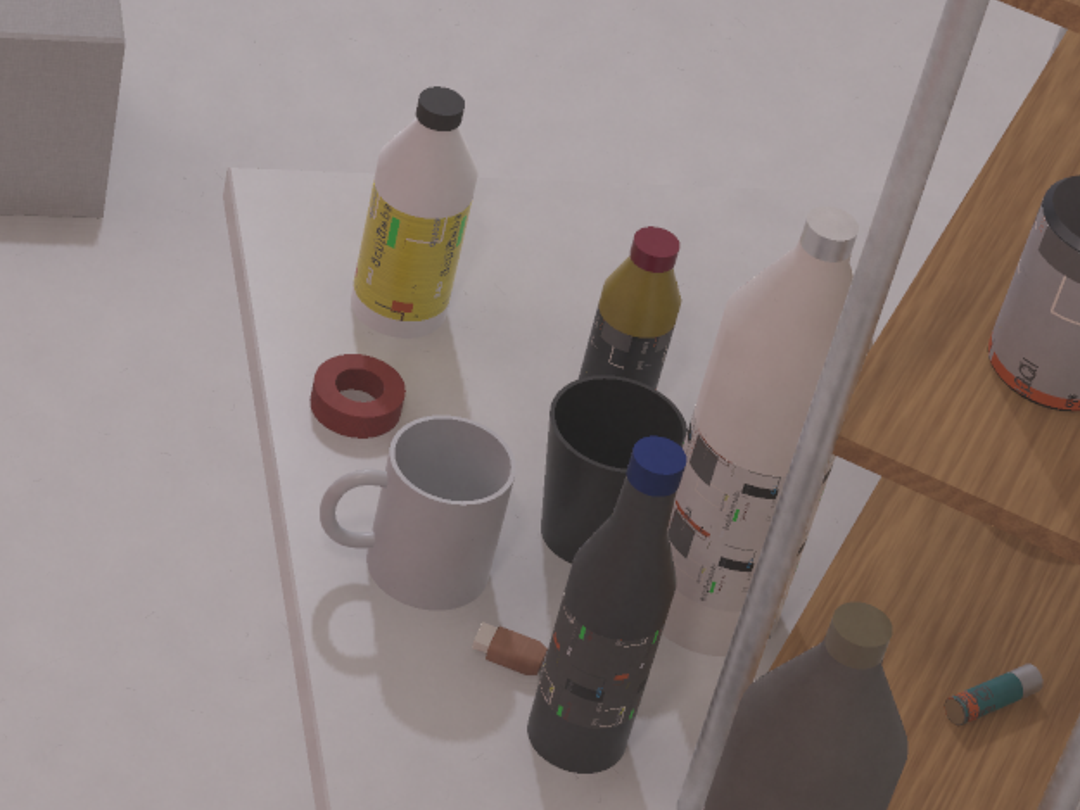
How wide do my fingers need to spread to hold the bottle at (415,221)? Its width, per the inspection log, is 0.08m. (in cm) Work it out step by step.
True size = 8.0 cm (from the question)
There's nothing to calculate: the width is 8.0 cm.
